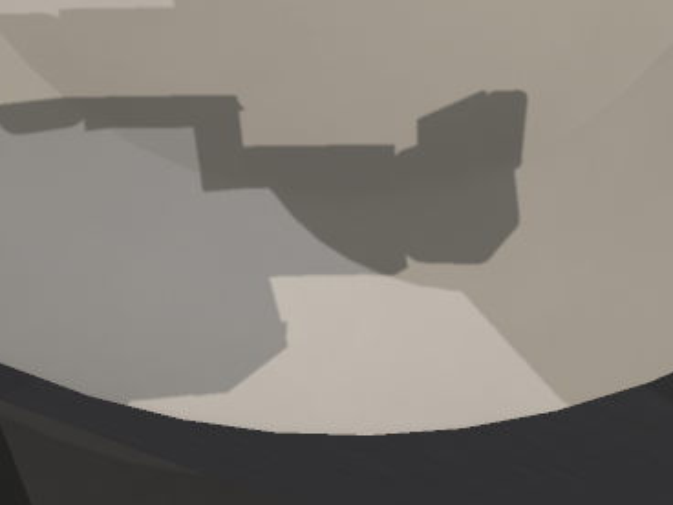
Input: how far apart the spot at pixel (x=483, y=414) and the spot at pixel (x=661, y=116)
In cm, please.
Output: 7cm
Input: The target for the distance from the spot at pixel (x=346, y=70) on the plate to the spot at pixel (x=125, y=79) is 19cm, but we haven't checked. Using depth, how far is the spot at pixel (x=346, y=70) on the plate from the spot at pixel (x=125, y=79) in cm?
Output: 3.9cm
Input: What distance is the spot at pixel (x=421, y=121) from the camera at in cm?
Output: 19.8cm
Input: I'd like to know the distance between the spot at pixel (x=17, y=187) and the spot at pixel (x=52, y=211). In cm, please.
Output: 0.8cm
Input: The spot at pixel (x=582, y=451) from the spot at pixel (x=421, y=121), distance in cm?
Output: 11.3cm
